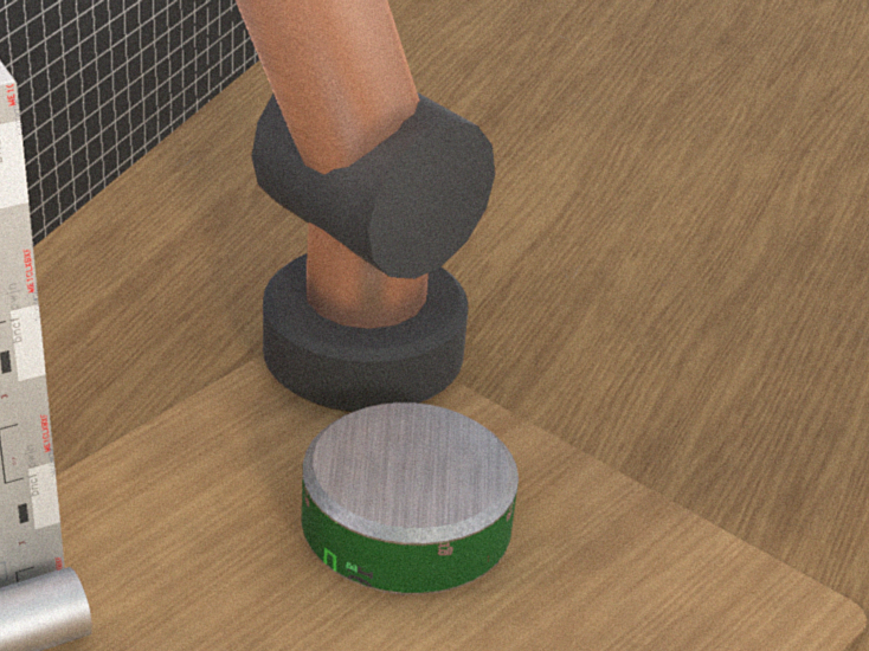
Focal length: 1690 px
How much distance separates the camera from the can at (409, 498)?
It's 64.6 cm away.
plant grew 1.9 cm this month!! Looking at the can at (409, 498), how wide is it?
I'd say 8.1 cm.
